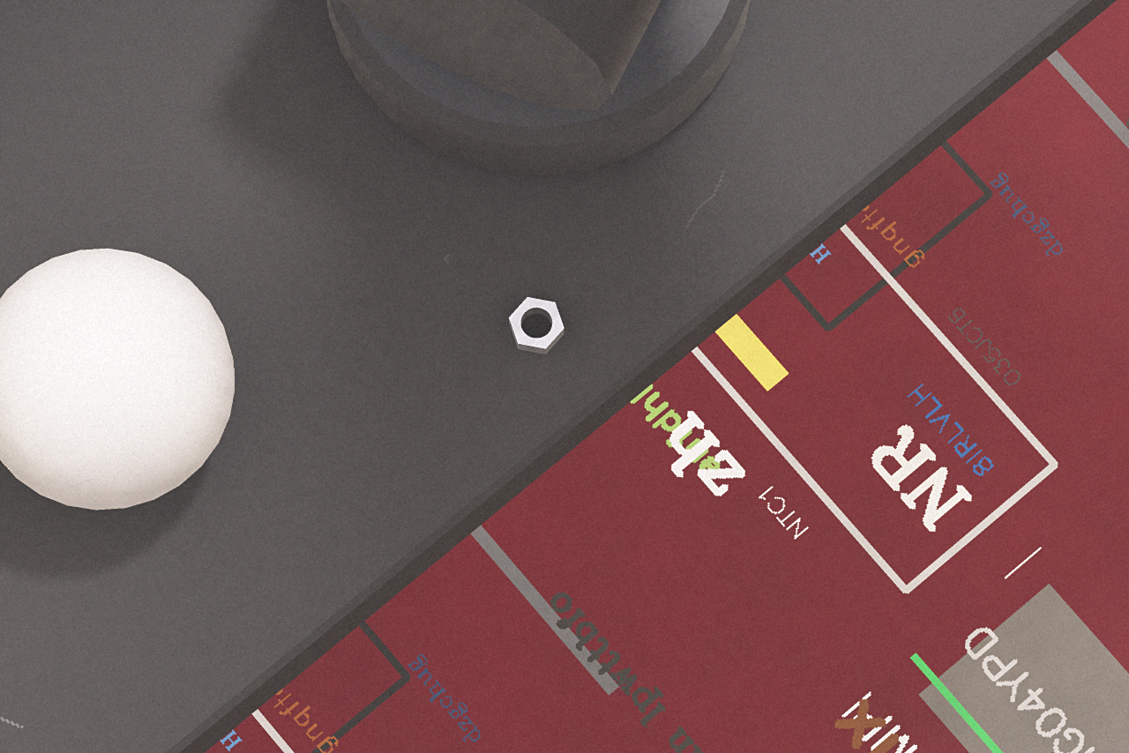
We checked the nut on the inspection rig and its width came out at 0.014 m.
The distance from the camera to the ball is 1.091 m.
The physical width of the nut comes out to 0.014 m.
